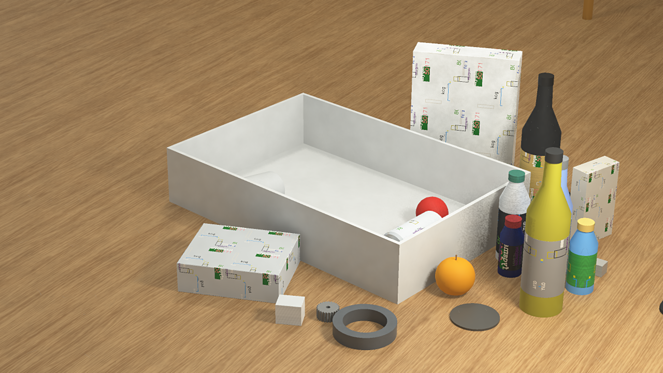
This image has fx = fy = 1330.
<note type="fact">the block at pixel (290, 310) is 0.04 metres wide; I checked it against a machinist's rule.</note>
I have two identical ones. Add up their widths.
That would be 0.08 metres.
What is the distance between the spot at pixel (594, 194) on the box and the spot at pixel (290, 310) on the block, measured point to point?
Going straight from the spot at pixel (594, 194) on the box to the spot at pixel (290, 310) on the block covers 0.52 metres.
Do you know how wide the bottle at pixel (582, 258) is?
The true width of the bottle at pixel (582, 258) is 0.04 metres.
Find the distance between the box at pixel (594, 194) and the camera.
The distance from the camera to the box at pixel (594, 194) is 2.02 metres.
